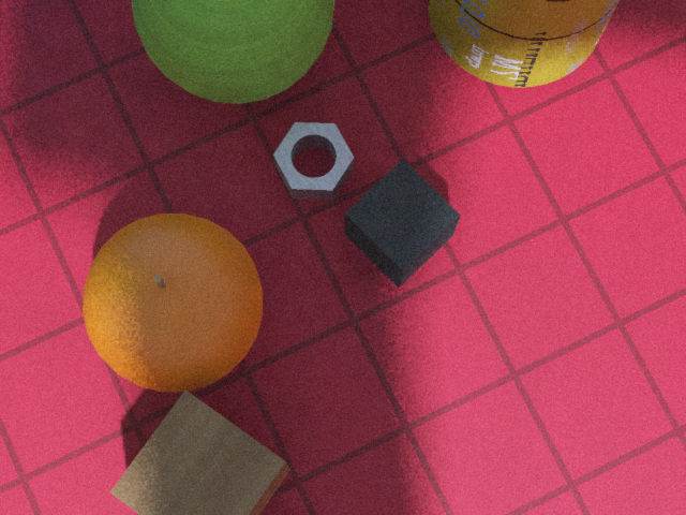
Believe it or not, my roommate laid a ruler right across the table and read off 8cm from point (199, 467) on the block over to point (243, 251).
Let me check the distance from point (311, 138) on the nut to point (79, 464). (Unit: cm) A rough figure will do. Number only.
16
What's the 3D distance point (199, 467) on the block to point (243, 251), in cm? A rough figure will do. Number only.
8
